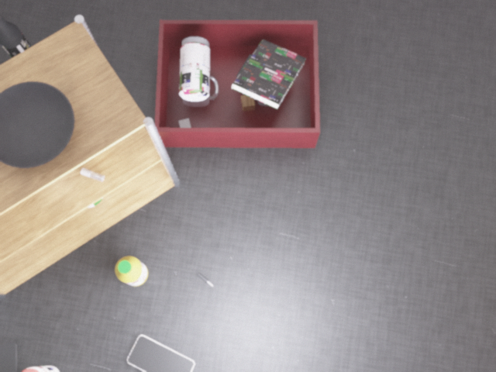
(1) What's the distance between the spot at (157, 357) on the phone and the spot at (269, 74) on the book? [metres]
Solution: About 0.74 m.
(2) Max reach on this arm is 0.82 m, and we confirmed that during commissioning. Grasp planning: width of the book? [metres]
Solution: 0.12 m, roughly.
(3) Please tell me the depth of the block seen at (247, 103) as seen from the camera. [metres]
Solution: The depth is 1.6 m.
